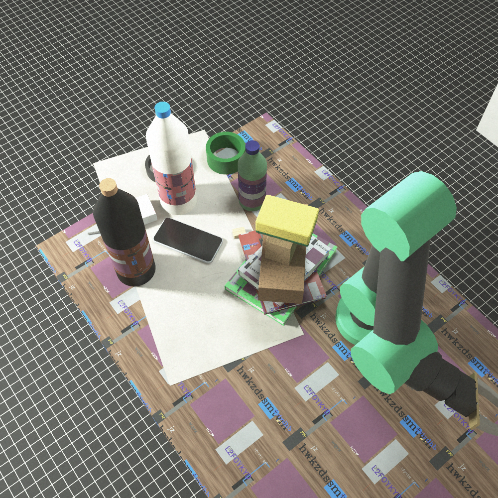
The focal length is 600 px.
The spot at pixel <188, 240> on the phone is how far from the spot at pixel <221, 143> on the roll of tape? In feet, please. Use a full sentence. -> The direct distance between the spot at pixel <221, 143> on the roll of tape and the spot at pixel <188, 240> on the phone works out to 1 ft.
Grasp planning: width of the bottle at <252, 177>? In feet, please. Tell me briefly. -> The true width of the bottle at <252, 177> is 0.2 ft.
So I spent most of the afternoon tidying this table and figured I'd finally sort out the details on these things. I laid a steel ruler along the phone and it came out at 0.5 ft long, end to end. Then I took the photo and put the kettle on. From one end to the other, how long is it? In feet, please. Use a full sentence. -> The overall length of the phone works out to 0.5 ft.
